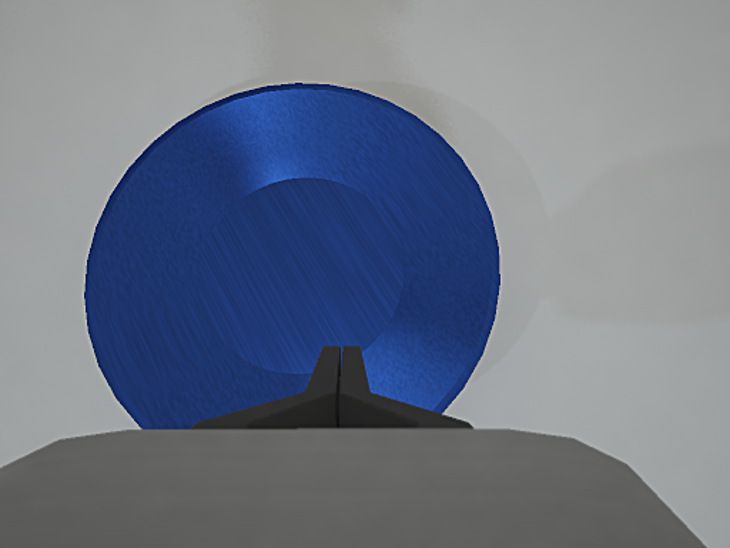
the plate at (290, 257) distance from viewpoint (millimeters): 158
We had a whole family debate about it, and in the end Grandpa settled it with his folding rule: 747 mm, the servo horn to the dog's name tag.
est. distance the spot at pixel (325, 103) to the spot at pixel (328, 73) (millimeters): 40
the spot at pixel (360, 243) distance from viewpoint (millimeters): 159
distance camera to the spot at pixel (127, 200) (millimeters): 146
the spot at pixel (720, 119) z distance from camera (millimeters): 179
